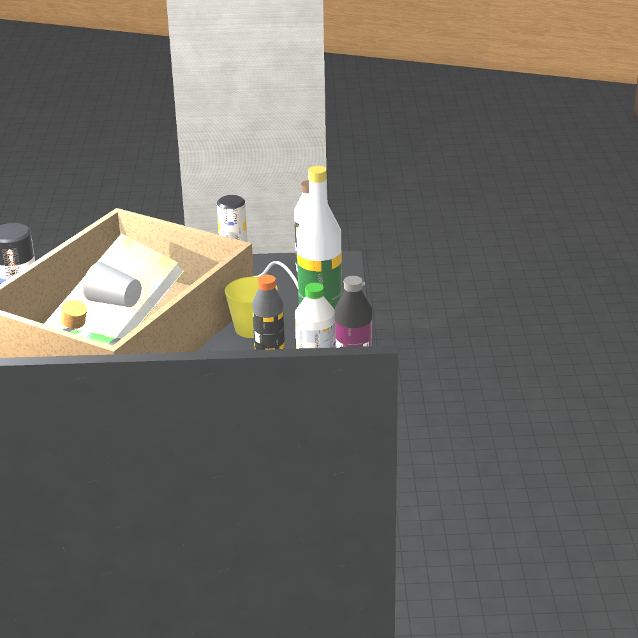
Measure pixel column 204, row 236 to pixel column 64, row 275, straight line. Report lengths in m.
0.26
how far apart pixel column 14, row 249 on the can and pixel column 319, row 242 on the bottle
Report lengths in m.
0.59
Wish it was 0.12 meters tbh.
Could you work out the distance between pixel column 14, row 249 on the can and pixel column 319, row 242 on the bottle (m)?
0.59
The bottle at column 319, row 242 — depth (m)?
2.23
